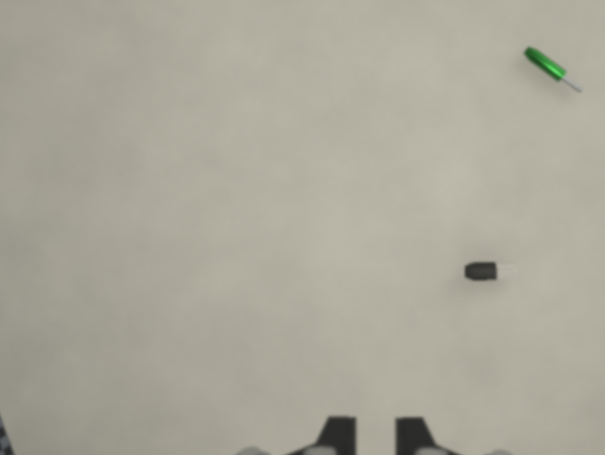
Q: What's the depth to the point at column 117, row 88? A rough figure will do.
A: 18 in
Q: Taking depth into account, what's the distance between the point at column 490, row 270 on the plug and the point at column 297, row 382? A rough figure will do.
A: 7 in
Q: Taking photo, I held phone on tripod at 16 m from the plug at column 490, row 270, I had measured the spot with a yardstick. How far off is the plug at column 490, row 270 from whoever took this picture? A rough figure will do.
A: That 16 m doesn't fit this picture. I'd estimate 16 in.
